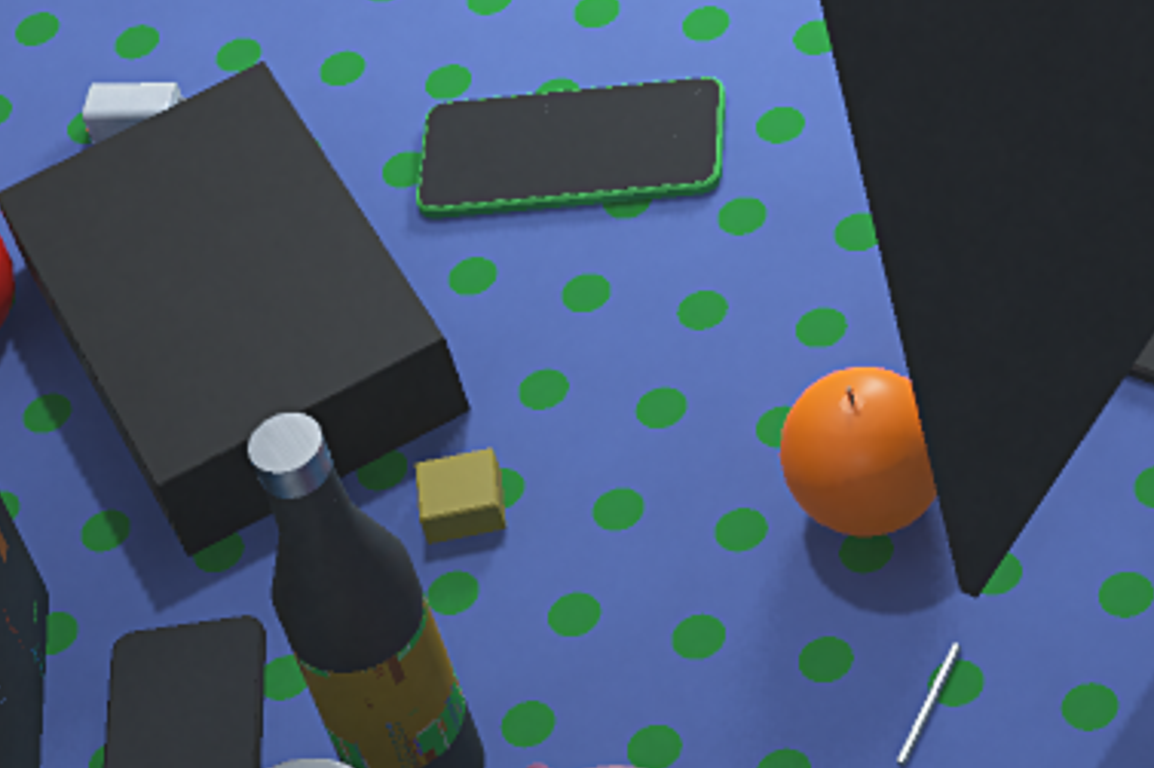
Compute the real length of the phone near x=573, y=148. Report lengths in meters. 0.15
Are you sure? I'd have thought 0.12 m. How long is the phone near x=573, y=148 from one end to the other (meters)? 0.15
